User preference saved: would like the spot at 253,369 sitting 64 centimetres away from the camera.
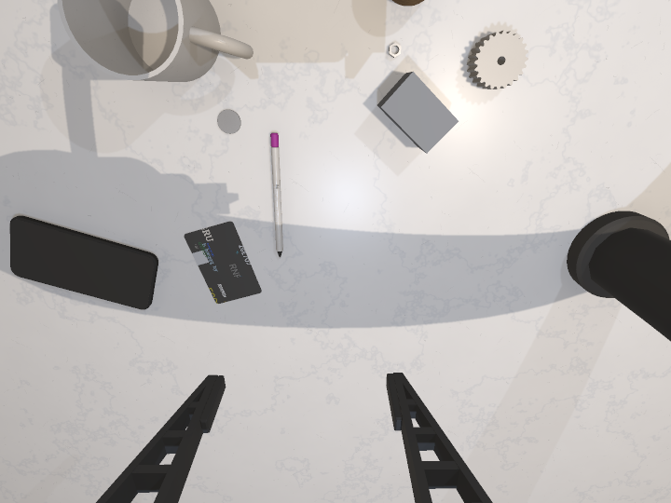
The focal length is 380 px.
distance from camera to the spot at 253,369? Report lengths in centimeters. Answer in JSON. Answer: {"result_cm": 45.4}
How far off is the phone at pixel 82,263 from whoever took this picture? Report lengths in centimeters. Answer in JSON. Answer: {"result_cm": 38.9}
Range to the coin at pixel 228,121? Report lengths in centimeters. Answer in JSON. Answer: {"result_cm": 33.9}
